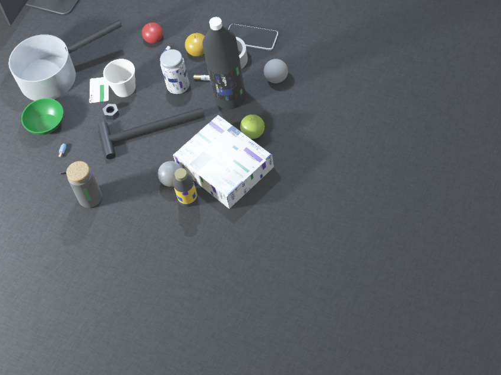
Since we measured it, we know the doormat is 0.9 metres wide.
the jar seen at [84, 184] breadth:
0.06 metres
